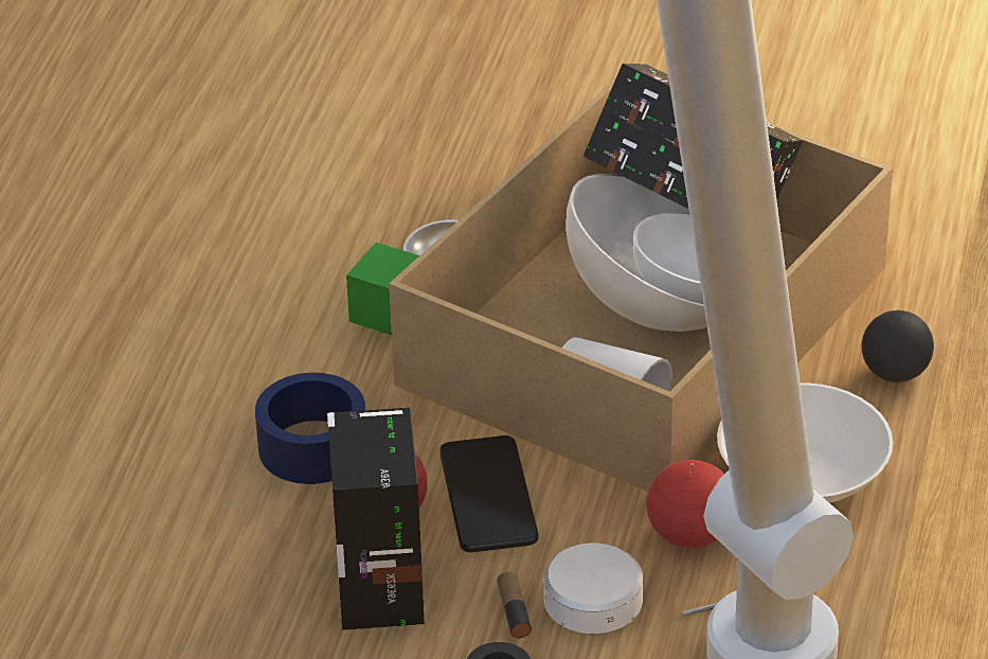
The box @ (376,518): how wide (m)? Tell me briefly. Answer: Edge to edge, the box @ (376,518) spans 0.07 metres.
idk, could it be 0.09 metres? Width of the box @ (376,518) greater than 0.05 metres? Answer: yes
